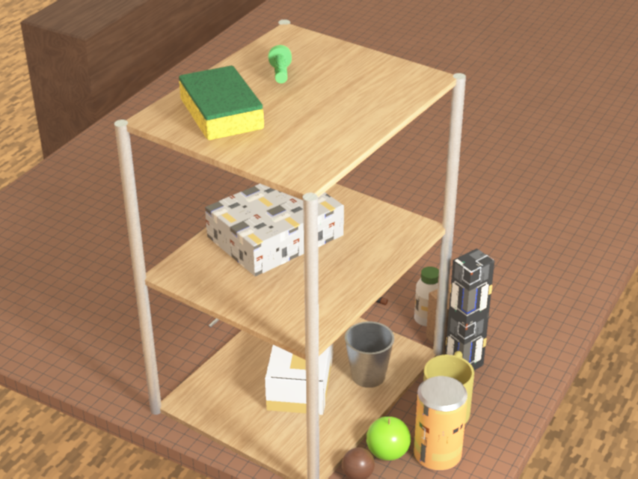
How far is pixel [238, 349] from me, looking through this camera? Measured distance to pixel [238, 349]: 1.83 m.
1.83 m.
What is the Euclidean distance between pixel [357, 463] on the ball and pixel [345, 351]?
Around 0.27 m.
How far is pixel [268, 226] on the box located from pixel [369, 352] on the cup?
Around 0.26 m.
